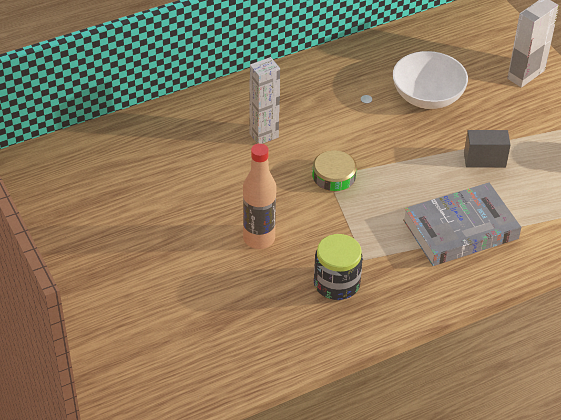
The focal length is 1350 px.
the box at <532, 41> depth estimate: 2.73 meters
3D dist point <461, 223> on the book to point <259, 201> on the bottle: 0.39 meters
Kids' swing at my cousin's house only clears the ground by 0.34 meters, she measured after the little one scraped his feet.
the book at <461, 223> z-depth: 2.51 meters
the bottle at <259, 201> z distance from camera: 2.41 meters
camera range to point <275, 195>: 2.43 meters
